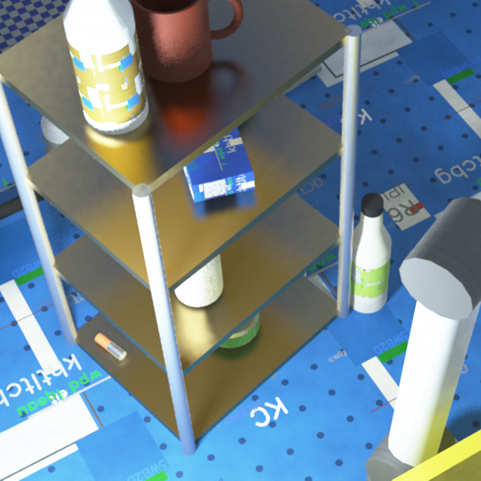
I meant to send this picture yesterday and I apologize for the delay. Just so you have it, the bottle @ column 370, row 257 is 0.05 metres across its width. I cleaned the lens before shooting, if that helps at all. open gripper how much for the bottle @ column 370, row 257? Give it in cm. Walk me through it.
Actual span ≈ 5.0 cm, as given
So the width is 5.0 cm.
